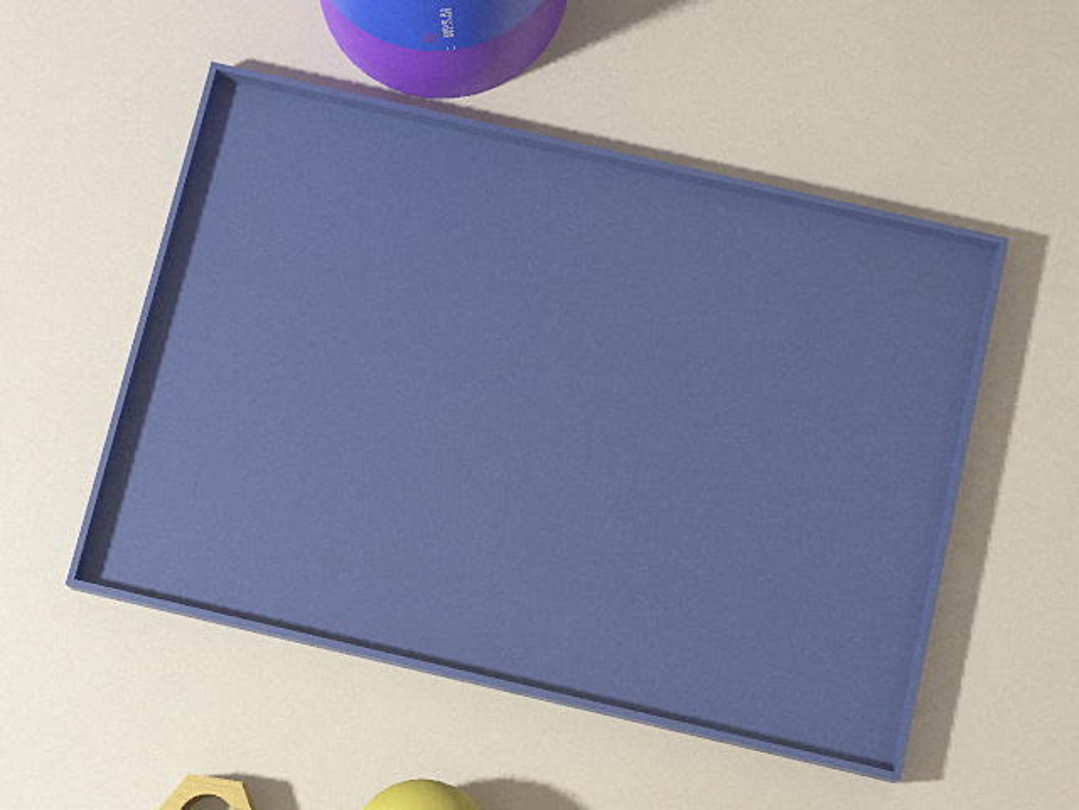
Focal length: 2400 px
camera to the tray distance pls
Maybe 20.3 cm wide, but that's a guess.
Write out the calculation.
True size ≈ 16.1 cm
Edge pixels: (481, 686), (605, 148)
Apparent size = √((605 − 481)² + (686 − 148)²) = 552 px
Depth = focal length × true size / apparent size = 2400 × 16.1 / 552 = 70.0 cm
